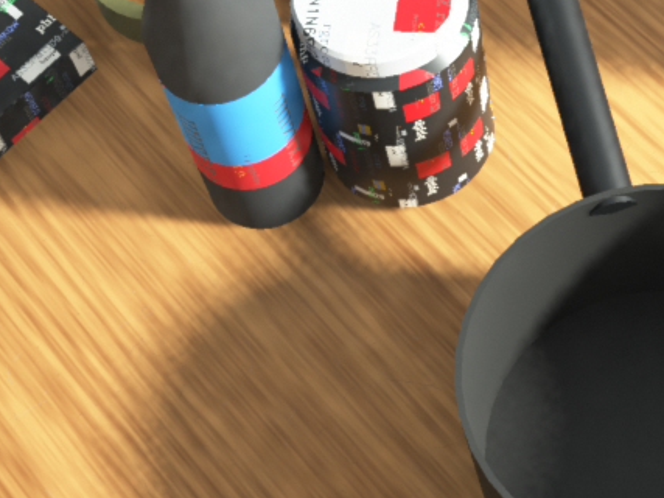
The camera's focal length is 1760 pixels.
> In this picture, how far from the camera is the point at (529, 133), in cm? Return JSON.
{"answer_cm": 87.7}
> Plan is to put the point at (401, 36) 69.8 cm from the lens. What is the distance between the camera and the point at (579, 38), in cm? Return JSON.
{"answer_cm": 77.2}
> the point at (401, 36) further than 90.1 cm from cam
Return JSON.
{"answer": false}
